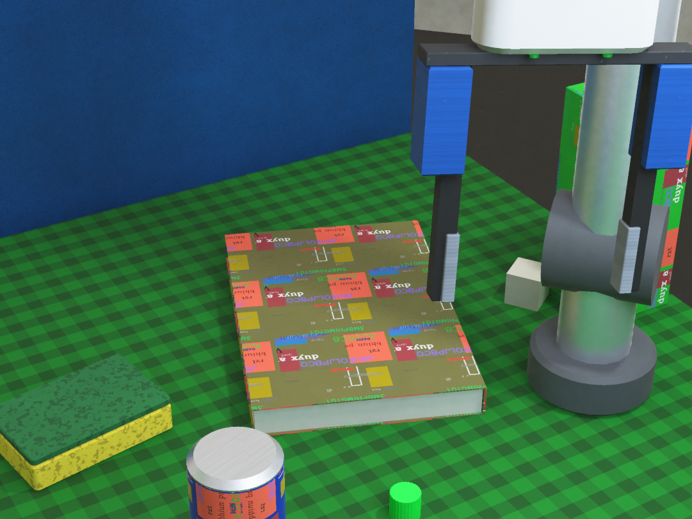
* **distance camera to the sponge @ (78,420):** 906 mm.
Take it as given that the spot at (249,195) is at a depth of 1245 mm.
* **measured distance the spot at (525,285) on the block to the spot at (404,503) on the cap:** 281 mm.
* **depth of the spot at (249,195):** 1245 mm.
